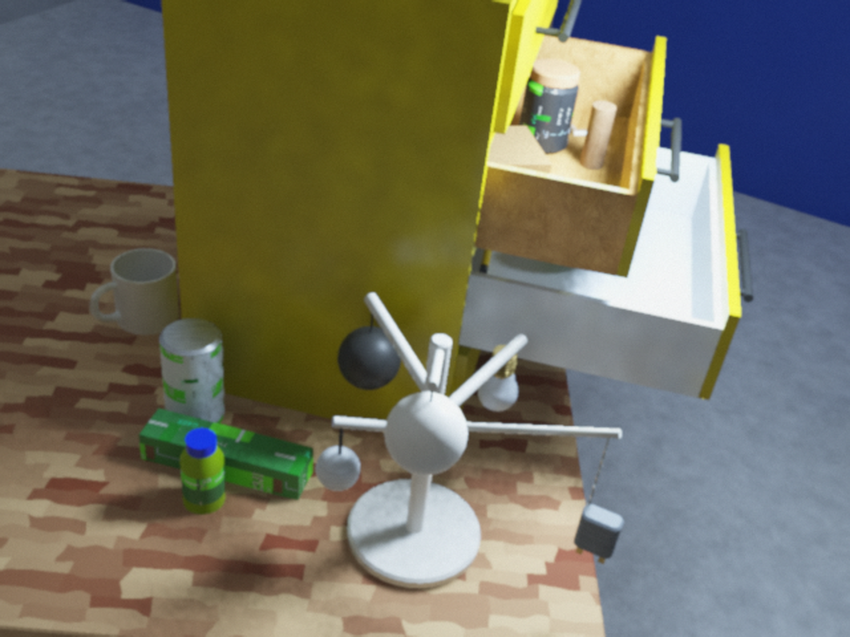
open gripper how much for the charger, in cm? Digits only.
3.6
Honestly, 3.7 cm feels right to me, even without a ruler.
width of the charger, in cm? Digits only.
3.6
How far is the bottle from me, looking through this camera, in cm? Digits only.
94.2
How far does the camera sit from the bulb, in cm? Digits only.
96.5
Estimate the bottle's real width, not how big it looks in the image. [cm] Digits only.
4.2
